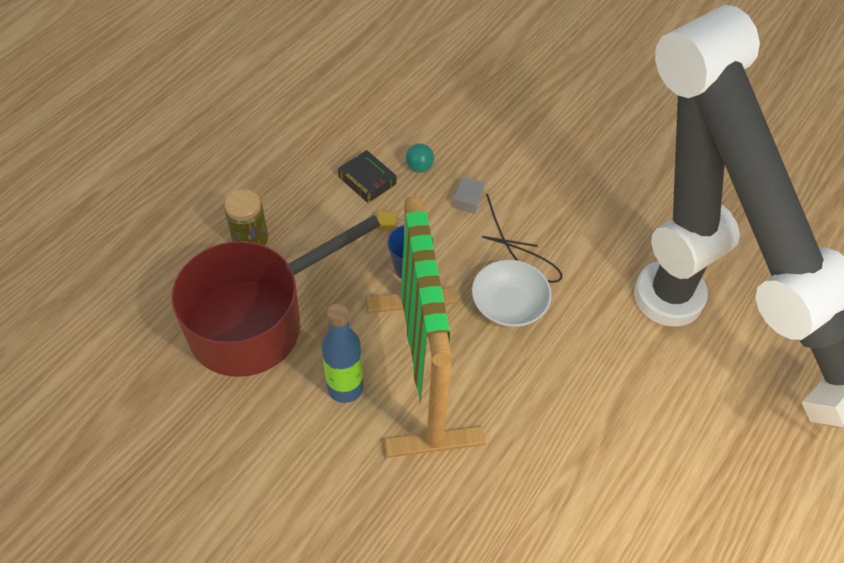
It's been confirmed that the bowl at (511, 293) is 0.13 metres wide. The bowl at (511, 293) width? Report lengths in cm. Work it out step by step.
Real size ≈ 13.0 cm (your figure)
There's nothing to calculate: the width is 13.0 cm.
